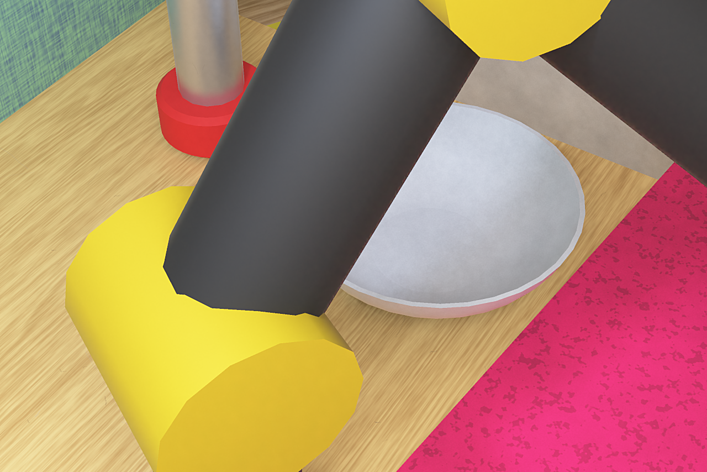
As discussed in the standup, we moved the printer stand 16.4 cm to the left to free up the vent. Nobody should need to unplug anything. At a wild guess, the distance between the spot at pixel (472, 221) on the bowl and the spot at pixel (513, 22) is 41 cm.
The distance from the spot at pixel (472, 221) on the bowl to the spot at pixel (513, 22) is 40.5 cm.
